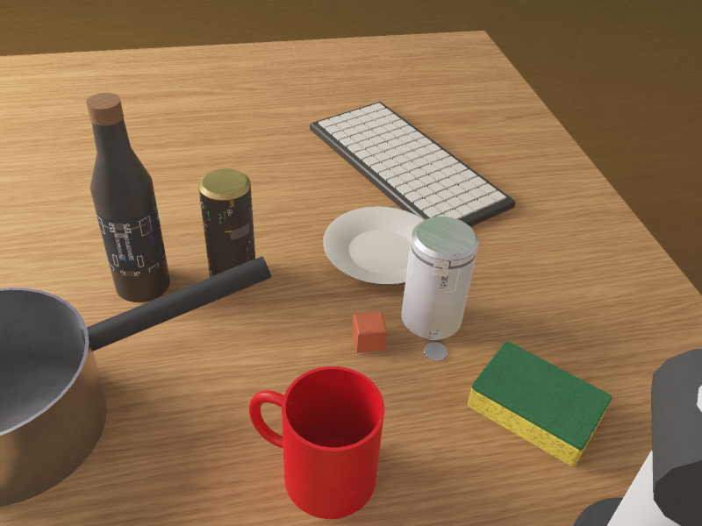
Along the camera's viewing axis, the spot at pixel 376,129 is 1026 millimeters out.
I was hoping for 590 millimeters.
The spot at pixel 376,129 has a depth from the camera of 1026 millimeters.
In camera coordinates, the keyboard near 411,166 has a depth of 960 millimeters.
